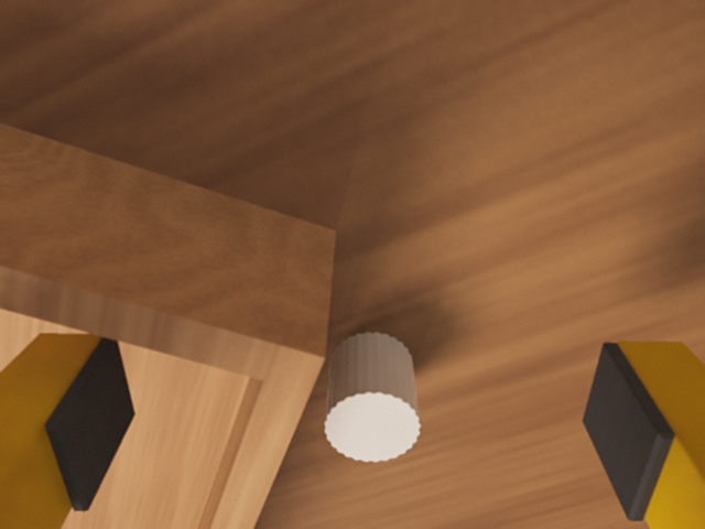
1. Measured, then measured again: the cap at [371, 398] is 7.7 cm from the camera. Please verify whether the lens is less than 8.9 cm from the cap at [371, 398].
yes
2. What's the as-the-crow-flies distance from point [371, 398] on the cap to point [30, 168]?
around 5 cm
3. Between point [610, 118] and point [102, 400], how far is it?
around 7 cm
